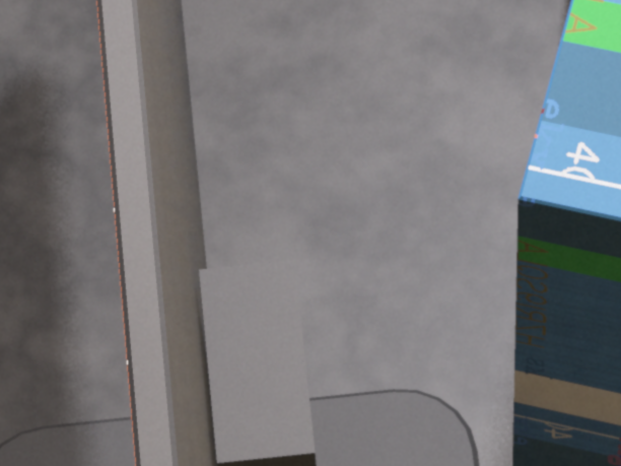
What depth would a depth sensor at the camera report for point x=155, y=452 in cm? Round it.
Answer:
About 69 cm.
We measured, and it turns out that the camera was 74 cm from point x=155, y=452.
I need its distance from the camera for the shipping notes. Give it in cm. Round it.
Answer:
The stated value is 74 cm.
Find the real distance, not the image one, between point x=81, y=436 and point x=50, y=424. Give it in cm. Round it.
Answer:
2 cm
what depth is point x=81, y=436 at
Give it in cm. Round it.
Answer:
The camera is 131 cm from point x=81, y=436.
